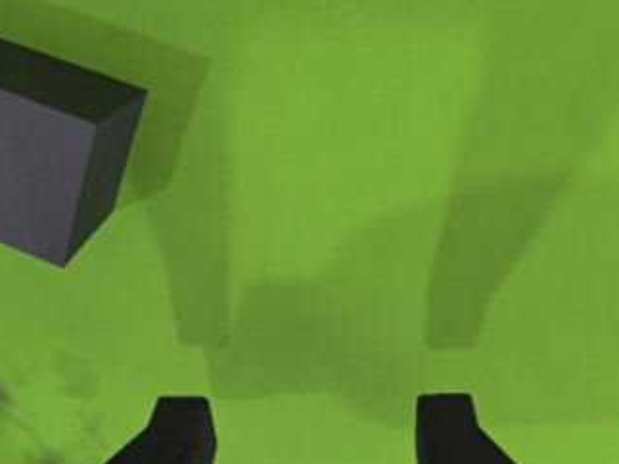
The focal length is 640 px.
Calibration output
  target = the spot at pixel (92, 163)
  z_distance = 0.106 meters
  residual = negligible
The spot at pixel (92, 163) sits 0.106 meters from the camera.
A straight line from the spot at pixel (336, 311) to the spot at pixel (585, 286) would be 0.057 meters long.
